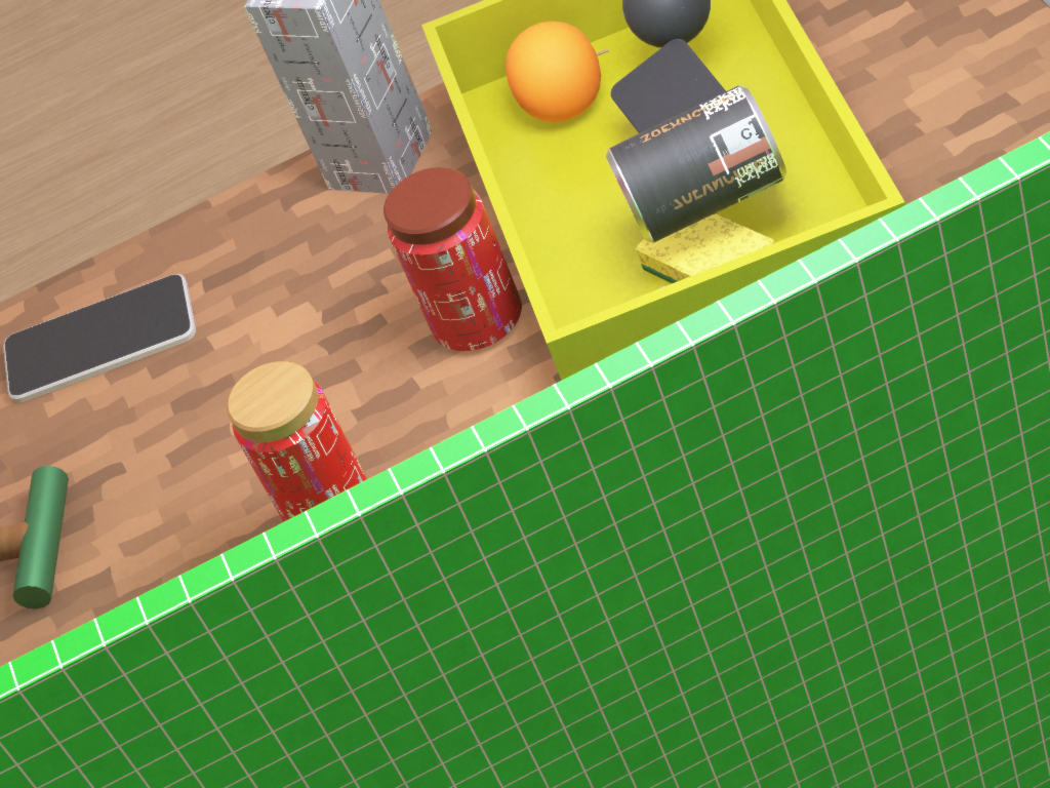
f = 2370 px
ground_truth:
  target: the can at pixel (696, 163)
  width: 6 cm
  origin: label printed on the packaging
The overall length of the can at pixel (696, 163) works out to 9 cm.
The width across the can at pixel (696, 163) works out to 6 cm.
